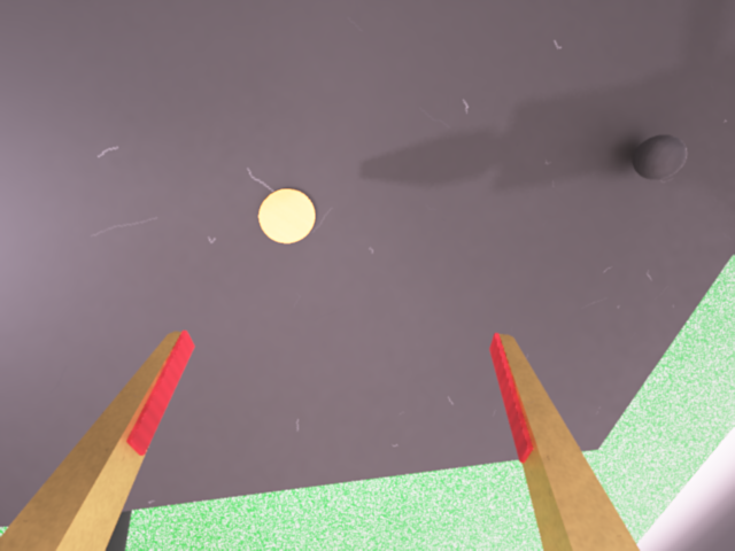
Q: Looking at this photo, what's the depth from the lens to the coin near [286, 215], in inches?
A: Close to 6.5 inches.
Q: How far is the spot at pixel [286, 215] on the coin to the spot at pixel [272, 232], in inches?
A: About 0.4 inches, straight-line.
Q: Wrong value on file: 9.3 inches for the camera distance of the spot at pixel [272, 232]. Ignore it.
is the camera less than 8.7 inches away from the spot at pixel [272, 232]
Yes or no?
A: yes
